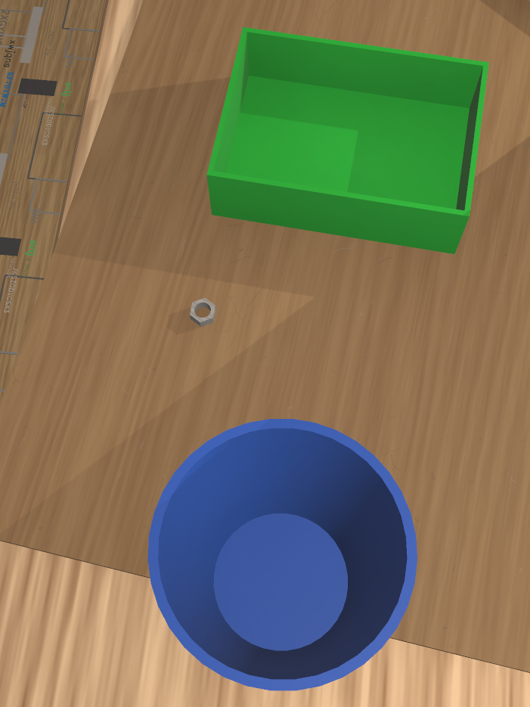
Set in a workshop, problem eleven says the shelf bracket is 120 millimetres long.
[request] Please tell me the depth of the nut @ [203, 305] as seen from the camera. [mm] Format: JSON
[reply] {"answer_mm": 385}
